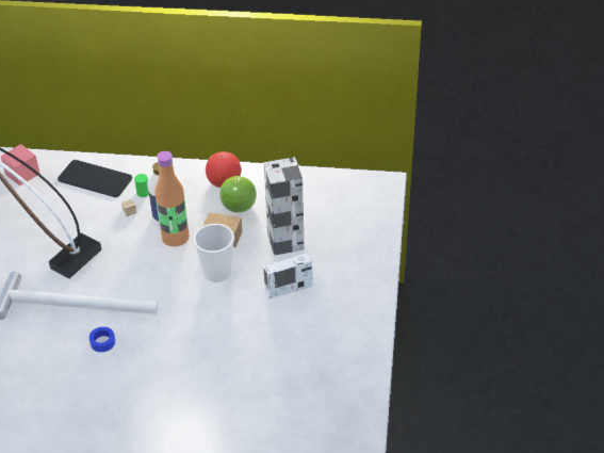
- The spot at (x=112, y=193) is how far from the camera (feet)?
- It's roughly 8.3 ft from the lens.
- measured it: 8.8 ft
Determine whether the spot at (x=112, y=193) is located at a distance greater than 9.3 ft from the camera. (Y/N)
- N.
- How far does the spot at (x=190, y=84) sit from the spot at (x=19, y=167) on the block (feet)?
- I get 1.9 ft.
